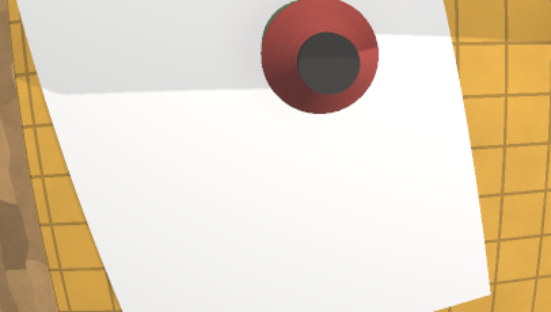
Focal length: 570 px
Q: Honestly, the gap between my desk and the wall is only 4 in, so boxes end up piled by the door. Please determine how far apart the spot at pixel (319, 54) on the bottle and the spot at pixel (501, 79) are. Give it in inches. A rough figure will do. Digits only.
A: 9
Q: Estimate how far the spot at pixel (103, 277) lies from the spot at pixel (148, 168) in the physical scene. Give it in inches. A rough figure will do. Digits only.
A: 4
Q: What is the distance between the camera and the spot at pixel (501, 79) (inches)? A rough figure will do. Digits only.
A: 17
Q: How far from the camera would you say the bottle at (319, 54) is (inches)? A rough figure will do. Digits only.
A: 11
